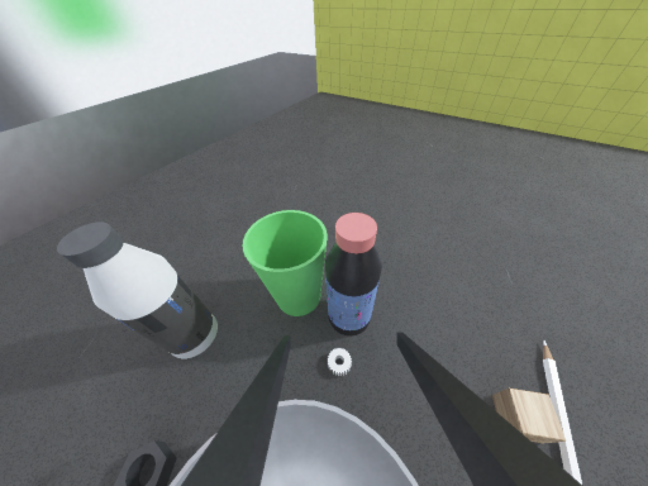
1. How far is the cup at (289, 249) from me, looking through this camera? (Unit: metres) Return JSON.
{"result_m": 0.281}
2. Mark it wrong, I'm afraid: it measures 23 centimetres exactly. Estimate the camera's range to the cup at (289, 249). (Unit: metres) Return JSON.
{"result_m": 0.23}
